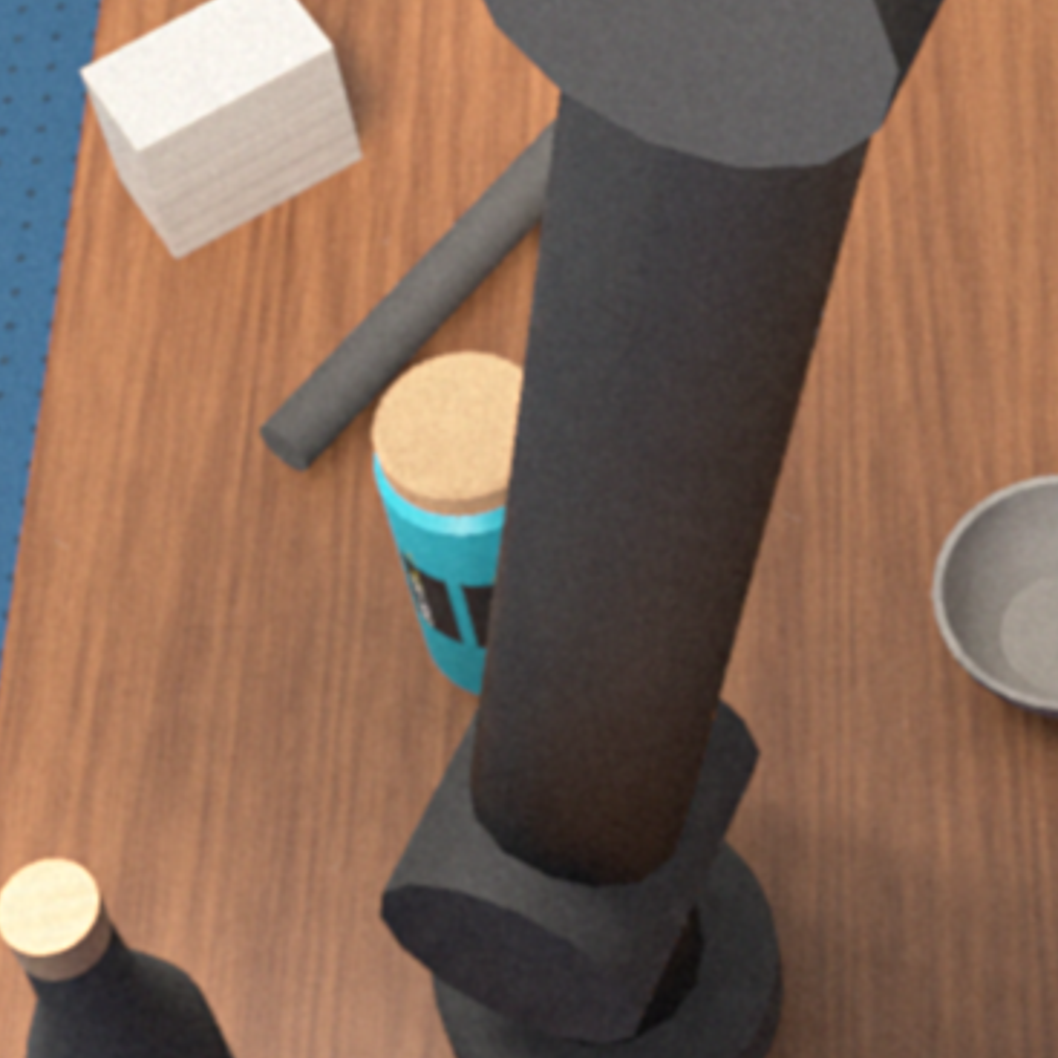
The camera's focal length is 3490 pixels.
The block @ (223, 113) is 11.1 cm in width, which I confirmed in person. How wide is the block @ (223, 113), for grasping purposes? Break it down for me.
Physical size = 11.1 cm (as stated)
No estimate is needed, so the answer is 11.1 cm.
